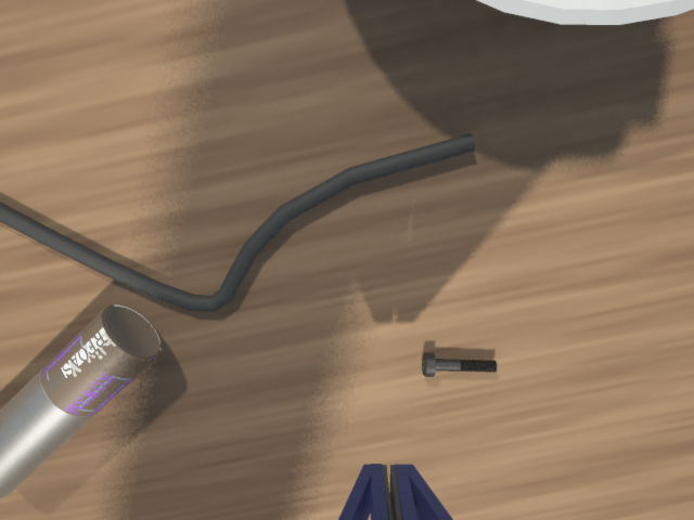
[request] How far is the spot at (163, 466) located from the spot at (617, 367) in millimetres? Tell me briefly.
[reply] Just about 157 millimeters.
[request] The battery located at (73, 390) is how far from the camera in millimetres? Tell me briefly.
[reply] Its depth is about 148 millimeters.
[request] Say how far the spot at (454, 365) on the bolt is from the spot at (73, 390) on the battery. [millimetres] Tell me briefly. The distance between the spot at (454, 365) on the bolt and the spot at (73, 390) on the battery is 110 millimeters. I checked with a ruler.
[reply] I'll go with the given 110 millimeters.
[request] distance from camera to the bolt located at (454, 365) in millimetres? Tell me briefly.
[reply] 161 millimeters.
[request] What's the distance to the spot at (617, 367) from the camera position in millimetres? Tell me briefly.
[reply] 168 millimeters.
